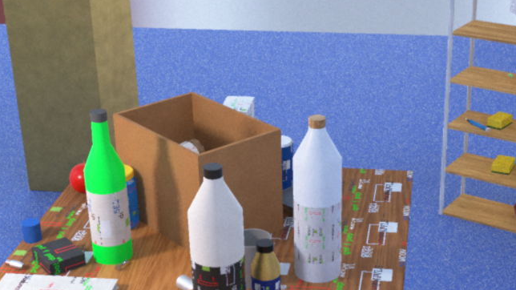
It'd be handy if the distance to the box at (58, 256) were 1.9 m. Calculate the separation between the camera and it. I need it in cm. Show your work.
Real size ≈ 8.2 cm
Opposite edges: (38, 263), (79, 249)
Apparent size = sqrt((79 - 38)^2 + (263 - 249)^2) = 43 px
Focal length ≈ 980 px
Depth = focal length * real size / apparent size = 980 * 8.2 / 43 = 186.9 cm
